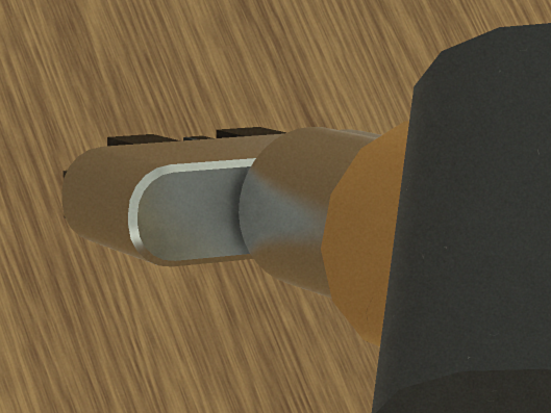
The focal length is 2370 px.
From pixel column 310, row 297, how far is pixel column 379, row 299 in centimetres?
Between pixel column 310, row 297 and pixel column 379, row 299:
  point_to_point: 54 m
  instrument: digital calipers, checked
That 54 m doesn't fit this picture. I'd estimate 53.9 centimetres.
